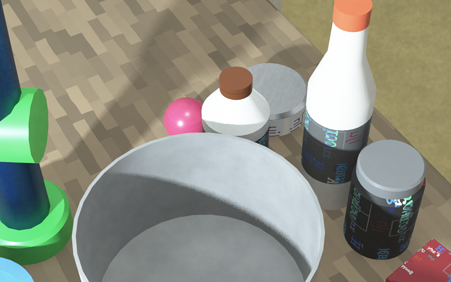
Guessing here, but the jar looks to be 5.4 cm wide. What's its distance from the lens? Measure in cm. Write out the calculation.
Actual span: about 6.2 cm
Edge pixels: (349, 190), (419, 208)
Span in pixels = sqrt((419 - 349)^2 + (208 - 190)^2) = 72 px
Focal length: about 840 px
Depth = focal length * actual span / span in pixels = 840 * 6.2 / 72 = 72.3 cm
